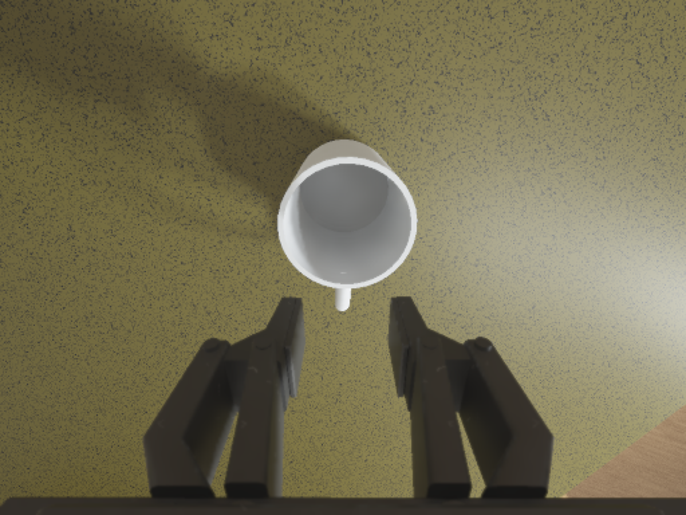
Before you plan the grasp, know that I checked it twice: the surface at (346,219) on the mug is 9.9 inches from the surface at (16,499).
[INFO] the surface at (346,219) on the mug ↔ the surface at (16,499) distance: 9.9 inches
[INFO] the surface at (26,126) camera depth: 10.1 inches
